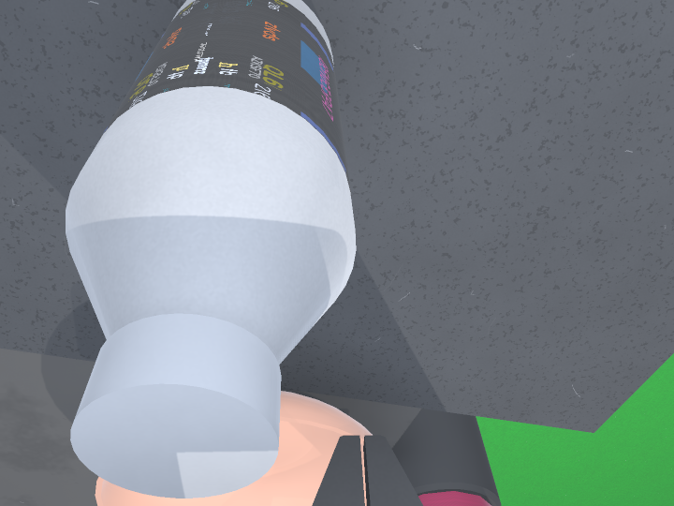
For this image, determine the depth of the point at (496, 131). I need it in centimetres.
22.3
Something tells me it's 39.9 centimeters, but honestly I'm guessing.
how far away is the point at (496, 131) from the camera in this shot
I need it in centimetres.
22.3
